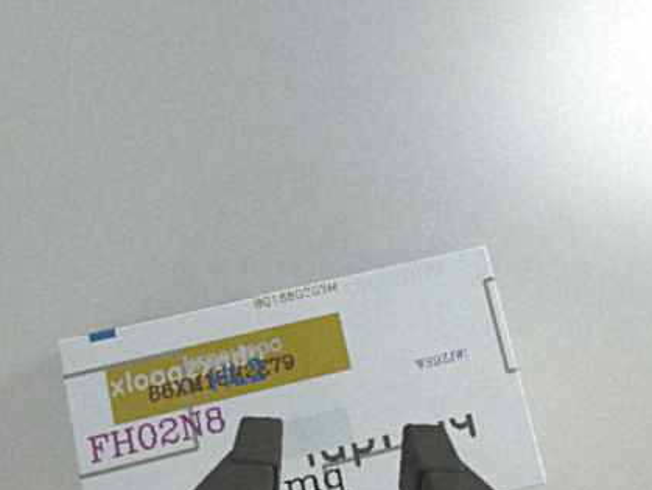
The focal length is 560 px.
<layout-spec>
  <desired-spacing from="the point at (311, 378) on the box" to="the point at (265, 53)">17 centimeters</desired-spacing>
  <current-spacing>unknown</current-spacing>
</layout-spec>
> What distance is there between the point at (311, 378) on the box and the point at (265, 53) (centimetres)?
Roughly 13.1 centimetres.
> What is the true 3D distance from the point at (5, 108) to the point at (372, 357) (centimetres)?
About 17 centimetres apart.
